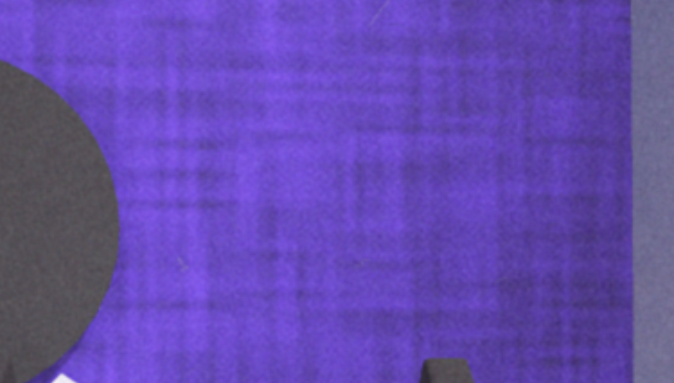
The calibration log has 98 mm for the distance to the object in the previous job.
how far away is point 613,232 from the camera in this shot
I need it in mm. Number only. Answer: 249
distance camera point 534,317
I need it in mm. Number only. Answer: 241
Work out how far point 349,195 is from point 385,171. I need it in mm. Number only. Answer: 12
